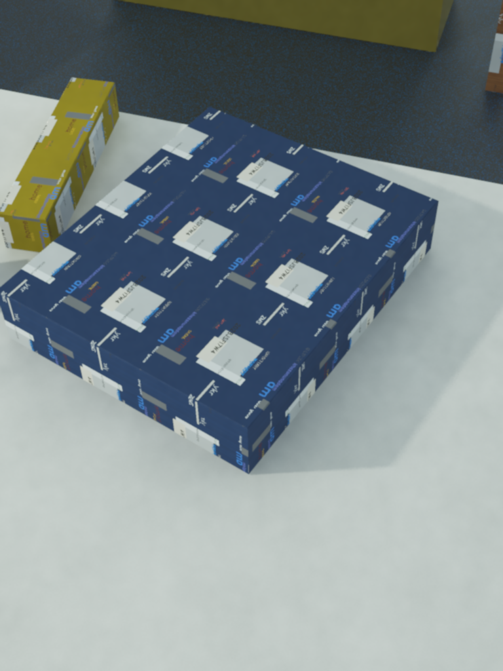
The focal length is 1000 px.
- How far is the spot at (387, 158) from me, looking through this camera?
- 220.1 cm
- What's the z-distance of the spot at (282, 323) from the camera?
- 71.1 cm
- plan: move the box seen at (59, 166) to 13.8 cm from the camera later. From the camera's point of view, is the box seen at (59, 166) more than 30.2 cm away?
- yes
